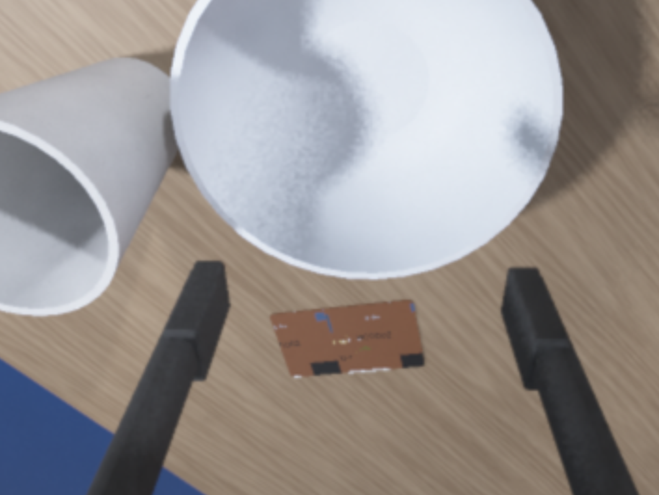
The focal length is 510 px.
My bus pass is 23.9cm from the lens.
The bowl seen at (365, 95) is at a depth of 22.5cm.
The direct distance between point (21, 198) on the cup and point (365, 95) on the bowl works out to 15.1cm.
